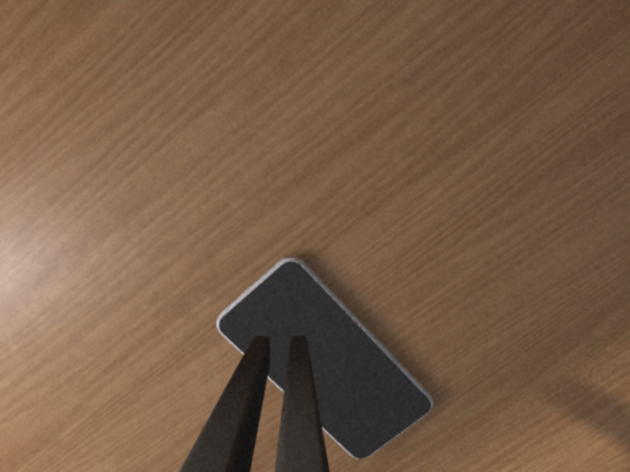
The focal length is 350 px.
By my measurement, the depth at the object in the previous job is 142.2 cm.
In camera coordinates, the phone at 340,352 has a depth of 24.3 cm.
